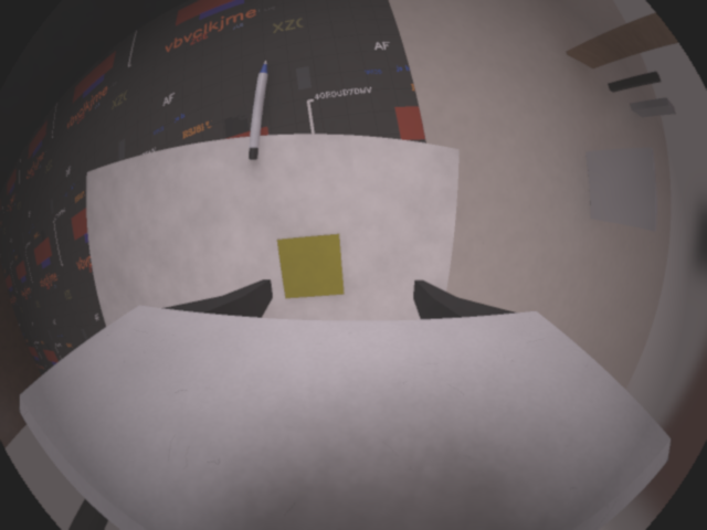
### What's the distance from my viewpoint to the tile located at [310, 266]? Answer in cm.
26.7

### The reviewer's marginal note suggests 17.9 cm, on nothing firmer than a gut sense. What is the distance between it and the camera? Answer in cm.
26.7

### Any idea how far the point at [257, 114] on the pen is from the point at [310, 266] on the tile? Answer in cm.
18.1

